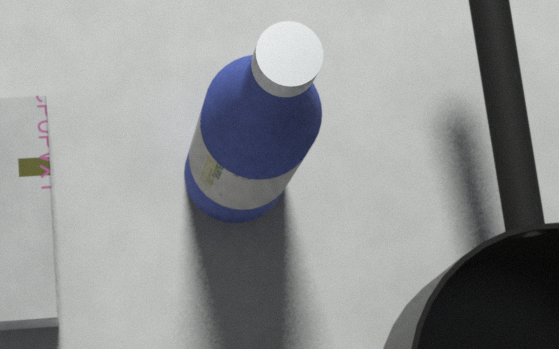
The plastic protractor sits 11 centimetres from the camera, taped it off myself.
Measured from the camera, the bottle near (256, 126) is 68 centimetres away.
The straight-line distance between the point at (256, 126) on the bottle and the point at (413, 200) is 21 centimetres.
